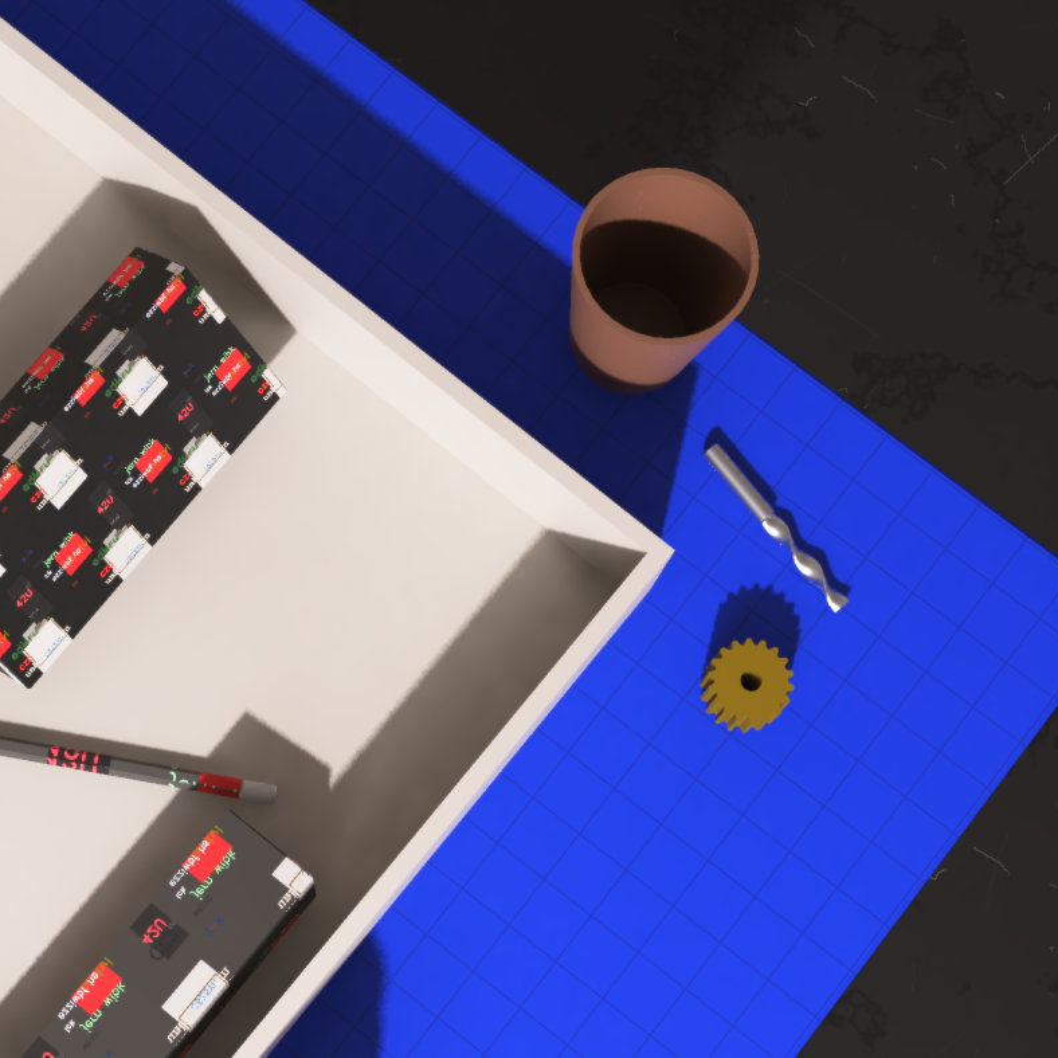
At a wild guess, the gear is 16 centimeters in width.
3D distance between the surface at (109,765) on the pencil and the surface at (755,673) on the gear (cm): 27
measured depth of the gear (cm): 134
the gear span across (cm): 4
